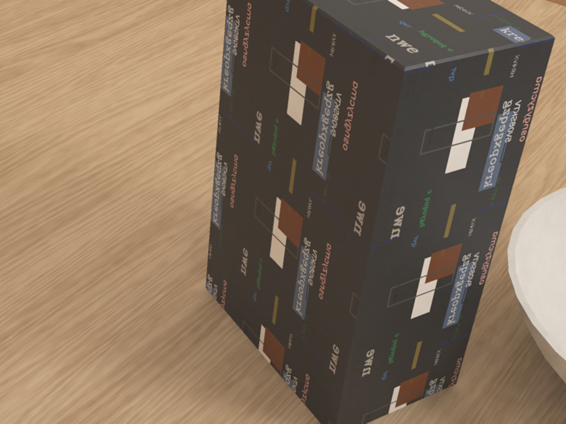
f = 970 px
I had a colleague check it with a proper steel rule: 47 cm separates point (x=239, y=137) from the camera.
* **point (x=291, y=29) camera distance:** 41 cm.
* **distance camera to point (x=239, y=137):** 47 cm.
